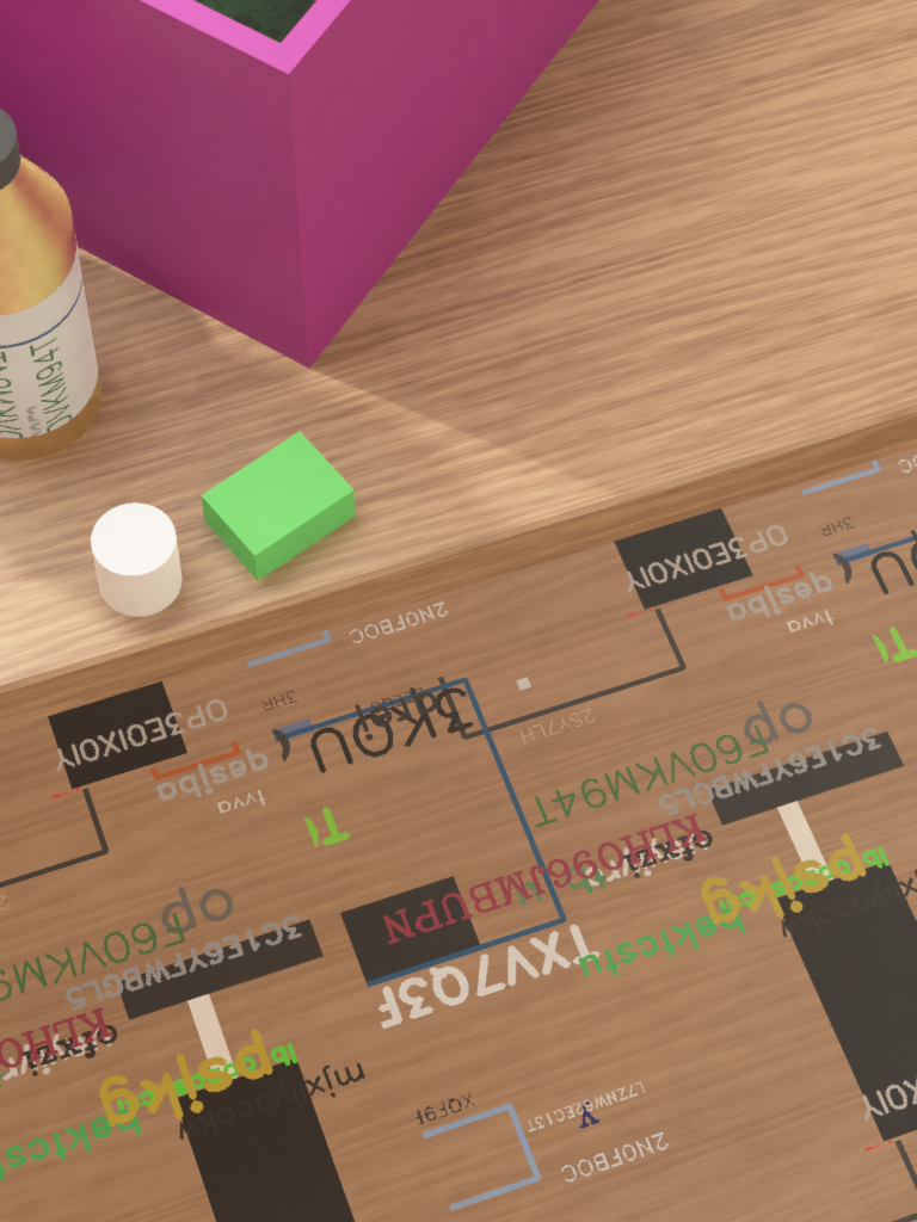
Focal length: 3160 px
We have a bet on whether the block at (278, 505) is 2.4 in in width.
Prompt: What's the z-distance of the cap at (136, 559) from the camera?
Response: The depth is 43.5 in.

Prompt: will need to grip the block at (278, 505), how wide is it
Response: Around 1.9 in, I'd say.

